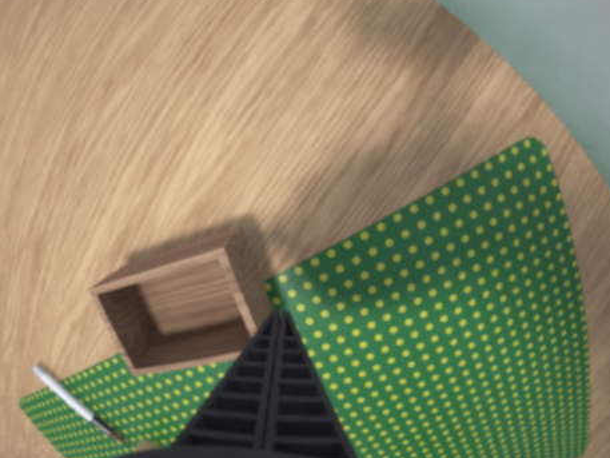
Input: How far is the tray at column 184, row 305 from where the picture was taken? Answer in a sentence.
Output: The tray at column 184, row 305 is at a depth of 234 mm.
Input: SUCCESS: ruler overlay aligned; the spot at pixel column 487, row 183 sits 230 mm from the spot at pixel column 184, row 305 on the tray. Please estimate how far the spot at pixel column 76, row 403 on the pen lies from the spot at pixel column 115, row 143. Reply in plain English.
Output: Straight-line distance, the spot at pixel column 76, row 403 on the pen to the spot at pixel column 115, row 143: 261 mm.
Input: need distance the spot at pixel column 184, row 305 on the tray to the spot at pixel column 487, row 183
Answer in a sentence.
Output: A straight line from the spot at pixel column 184, row 305 on the tray to the spot at pixel column 487, row 183 would be 230 mm long.
